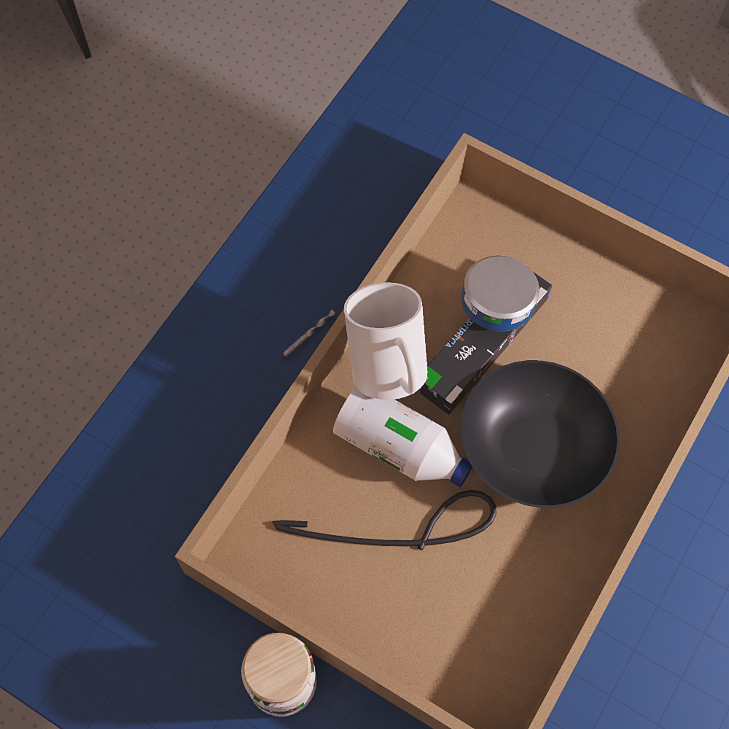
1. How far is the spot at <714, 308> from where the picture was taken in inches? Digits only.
55.9
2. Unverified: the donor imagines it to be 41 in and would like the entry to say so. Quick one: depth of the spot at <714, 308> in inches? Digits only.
55.9
